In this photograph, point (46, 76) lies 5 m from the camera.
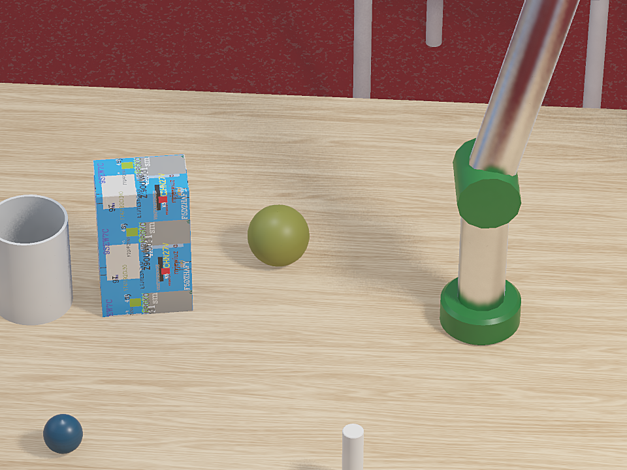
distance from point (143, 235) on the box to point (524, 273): 0.42 m
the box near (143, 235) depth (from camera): 3.01 m
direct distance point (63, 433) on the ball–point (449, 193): 0.59 m
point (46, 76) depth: 5 m
